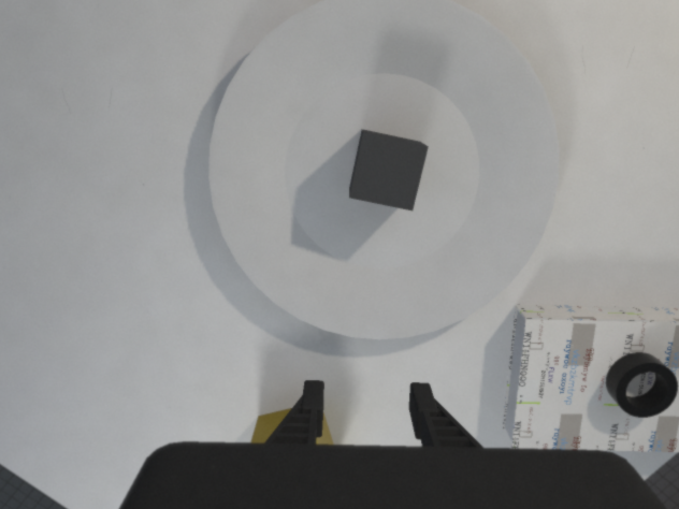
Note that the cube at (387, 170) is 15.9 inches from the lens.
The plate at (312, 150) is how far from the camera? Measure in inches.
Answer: around 17.6 inches
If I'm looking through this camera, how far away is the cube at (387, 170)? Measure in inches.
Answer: 15.9 inches
